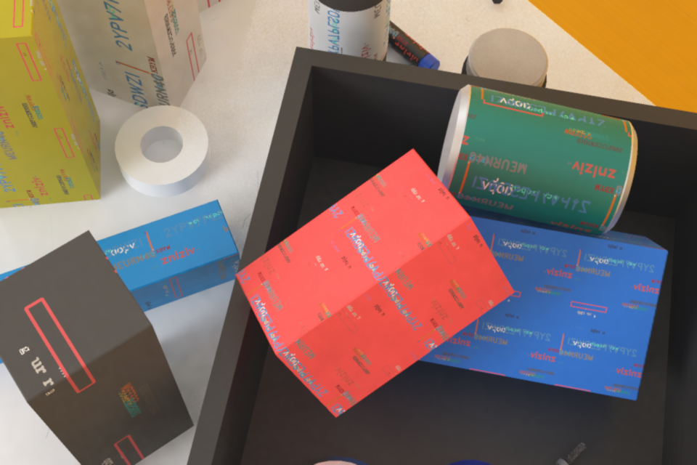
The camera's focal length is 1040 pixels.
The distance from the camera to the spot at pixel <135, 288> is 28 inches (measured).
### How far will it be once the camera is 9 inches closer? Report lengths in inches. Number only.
19

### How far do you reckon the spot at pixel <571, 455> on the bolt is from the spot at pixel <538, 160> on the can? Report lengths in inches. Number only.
8.2

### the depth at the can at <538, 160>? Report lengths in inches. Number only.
24.7

